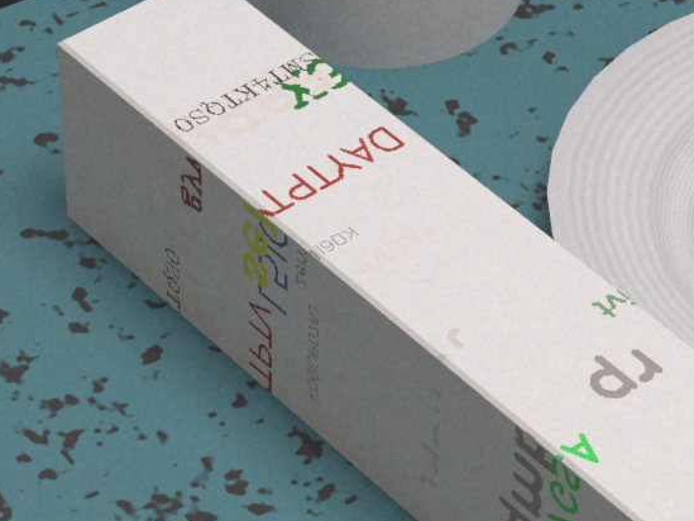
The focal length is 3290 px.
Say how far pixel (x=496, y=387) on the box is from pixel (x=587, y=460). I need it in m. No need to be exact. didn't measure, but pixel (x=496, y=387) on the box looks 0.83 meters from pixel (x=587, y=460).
0.02
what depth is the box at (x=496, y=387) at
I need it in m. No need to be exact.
0.56
